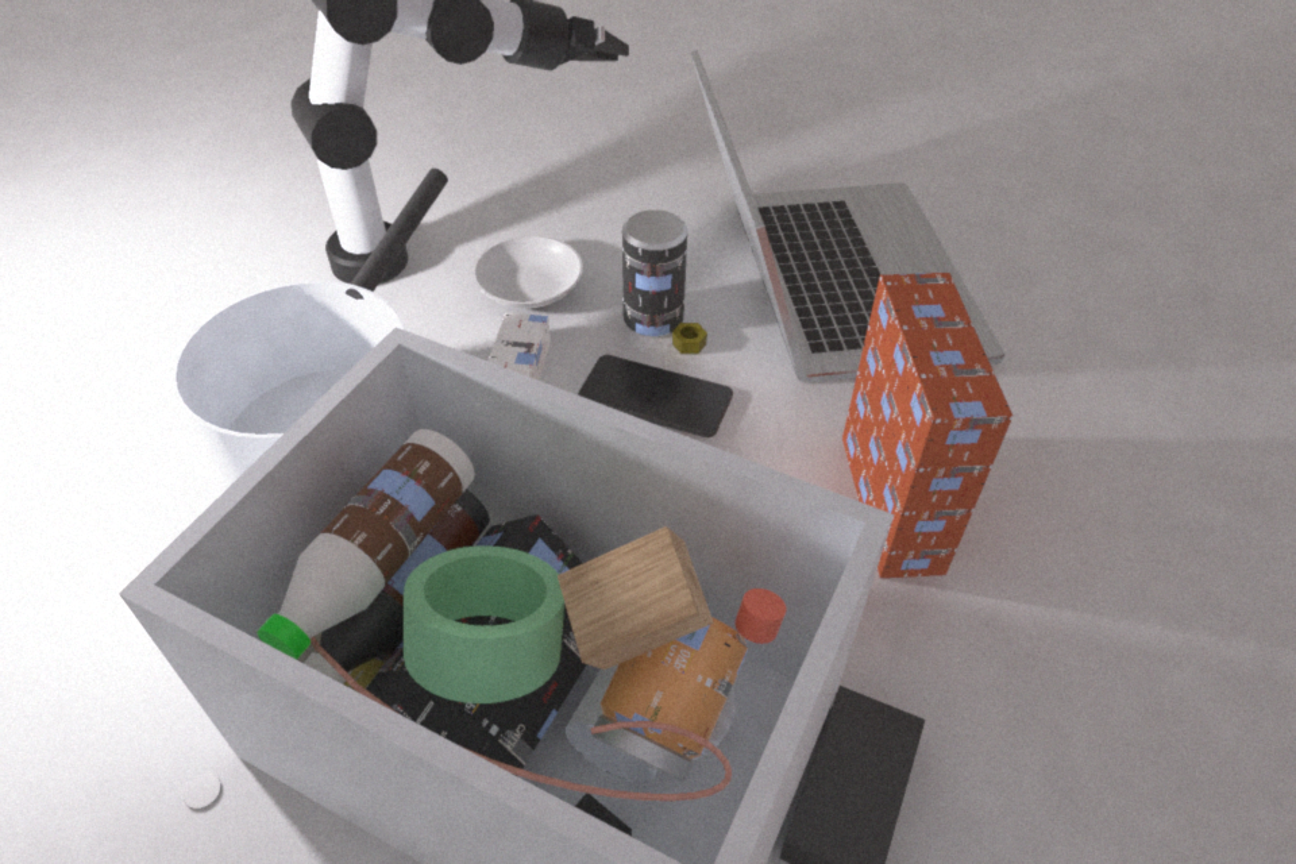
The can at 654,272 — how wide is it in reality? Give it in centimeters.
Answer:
6.3
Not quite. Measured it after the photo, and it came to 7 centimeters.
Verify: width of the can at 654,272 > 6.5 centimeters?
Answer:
Yes.
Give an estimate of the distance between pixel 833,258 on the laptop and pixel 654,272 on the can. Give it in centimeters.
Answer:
28.4
